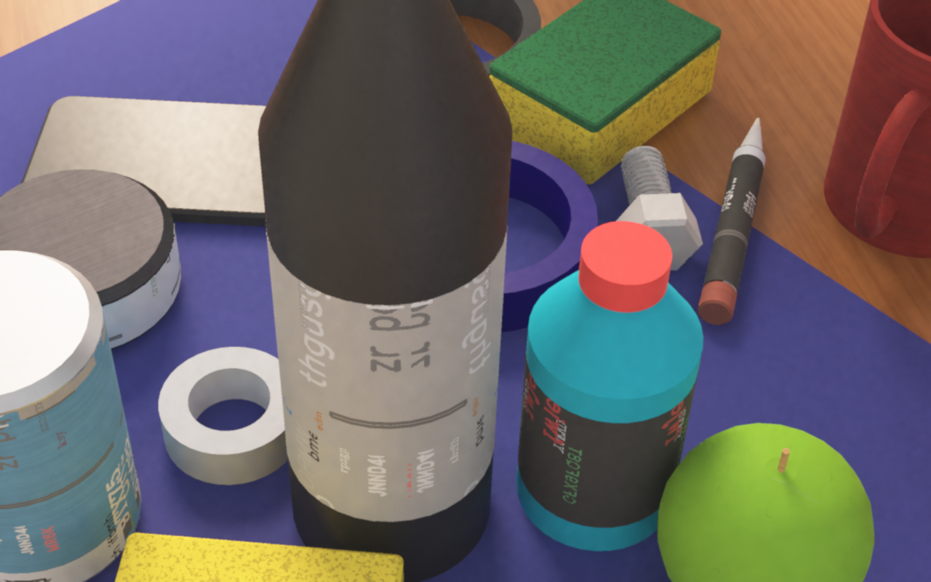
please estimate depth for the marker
approx. 27.1 inches
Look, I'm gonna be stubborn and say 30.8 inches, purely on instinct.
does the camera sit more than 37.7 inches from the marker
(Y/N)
N
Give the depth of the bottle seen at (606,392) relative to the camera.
approx. 20.7 inches
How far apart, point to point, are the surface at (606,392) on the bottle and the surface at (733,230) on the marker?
approx. 7.5 inches
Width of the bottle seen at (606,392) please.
approx. 2.3 inches
